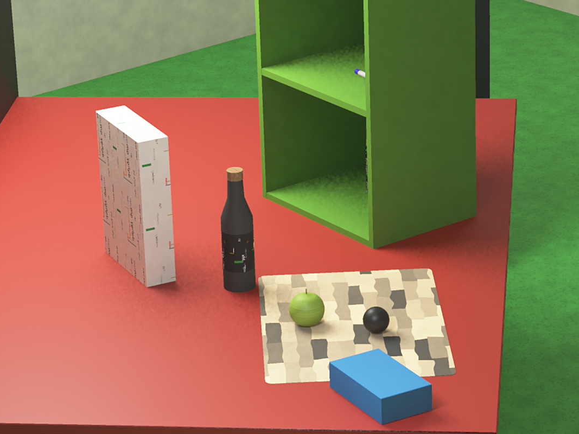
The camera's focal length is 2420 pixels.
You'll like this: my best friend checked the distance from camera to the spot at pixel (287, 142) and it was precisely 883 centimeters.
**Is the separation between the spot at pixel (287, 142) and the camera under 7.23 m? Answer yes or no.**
No

